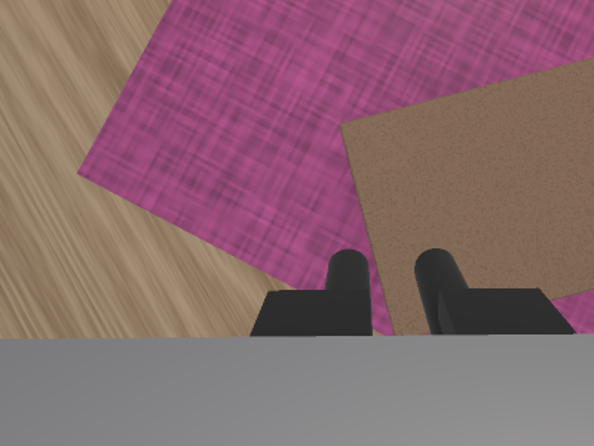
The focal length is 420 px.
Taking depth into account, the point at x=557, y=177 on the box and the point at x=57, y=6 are 34.4cm apart.
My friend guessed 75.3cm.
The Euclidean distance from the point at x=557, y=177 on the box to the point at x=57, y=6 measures 34.4cm.
